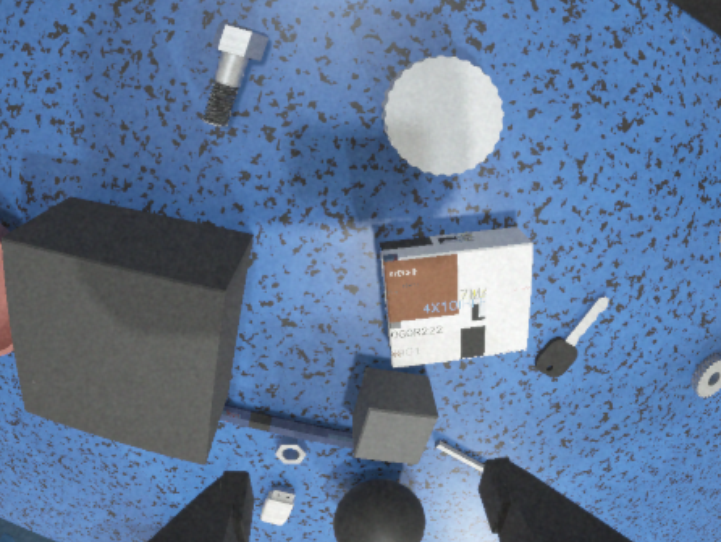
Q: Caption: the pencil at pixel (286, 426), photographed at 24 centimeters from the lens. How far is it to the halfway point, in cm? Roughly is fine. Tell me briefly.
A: It works out to 12 centimeters.
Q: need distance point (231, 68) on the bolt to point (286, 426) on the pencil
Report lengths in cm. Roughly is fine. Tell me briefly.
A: It comes to 18 centimeters.
